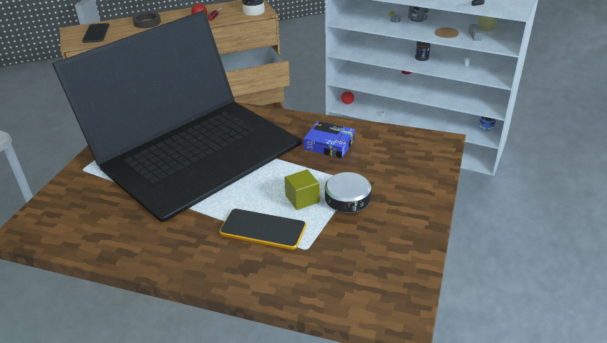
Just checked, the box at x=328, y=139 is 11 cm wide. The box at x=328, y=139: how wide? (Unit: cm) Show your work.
True span = 11.0 cm (your figure)
There's nothing to calculate: the width is 11.0 cm.
